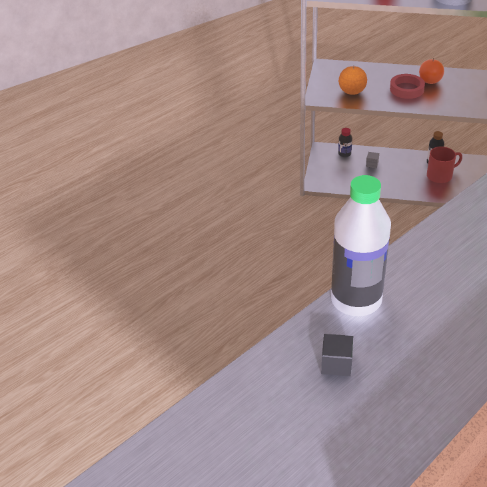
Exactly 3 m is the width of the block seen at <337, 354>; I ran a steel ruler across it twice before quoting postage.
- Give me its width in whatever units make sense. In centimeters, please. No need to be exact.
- It looks closer to 3 centimetres, so I'd double-check that 3 m.
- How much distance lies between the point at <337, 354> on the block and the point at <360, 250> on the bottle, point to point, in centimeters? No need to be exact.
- 11 centimetres
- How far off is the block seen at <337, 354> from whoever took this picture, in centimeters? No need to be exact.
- 76 centimetres
